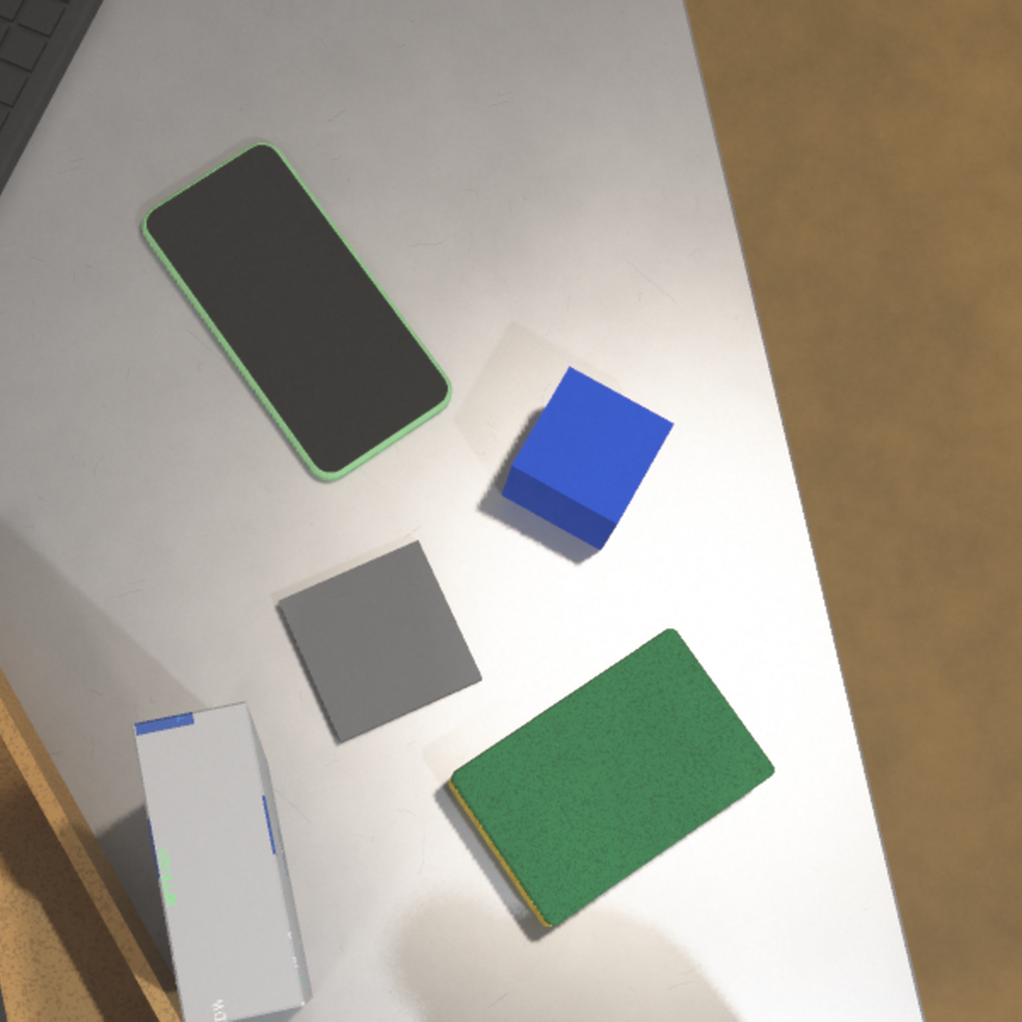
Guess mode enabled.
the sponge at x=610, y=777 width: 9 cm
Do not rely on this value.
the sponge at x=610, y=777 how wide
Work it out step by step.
Depth: about 75.3 cm
Edge pixels: (559, 701), (662, 851)
Size in pixels = sqrt((662 - 559)^2 + (851 - 701)^2) = 182 px
Focal length: about 1850 px
Physical size = depth * size in pixels / focal length = 75.3 * 182 / 1850 = 7.4 cm
